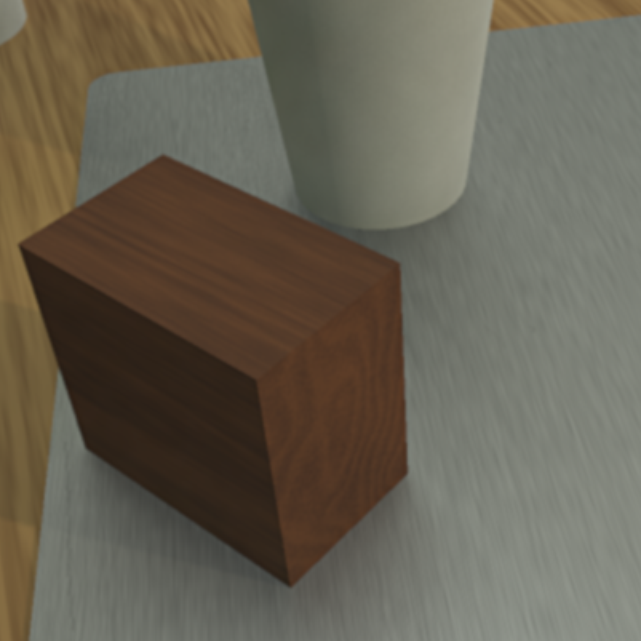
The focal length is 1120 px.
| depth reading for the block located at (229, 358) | 8 inches |
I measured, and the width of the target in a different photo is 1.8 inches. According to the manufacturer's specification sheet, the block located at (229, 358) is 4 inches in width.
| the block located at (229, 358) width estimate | 4 inches |
